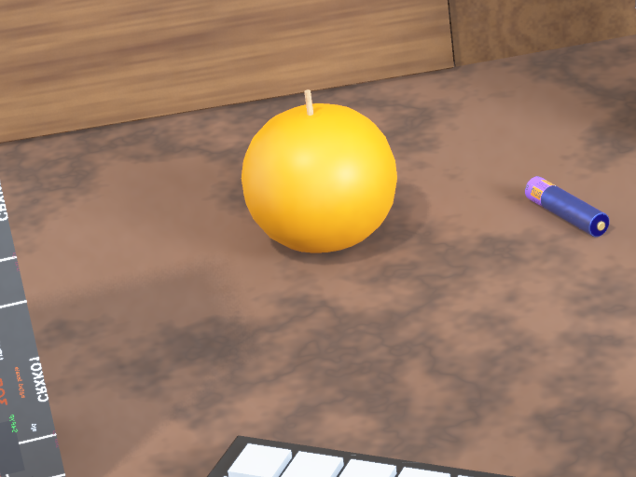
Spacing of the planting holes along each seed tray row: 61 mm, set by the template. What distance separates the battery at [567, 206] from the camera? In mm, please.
815 mm
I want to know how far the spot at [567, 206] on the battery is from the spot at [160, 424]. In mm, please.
197 mm
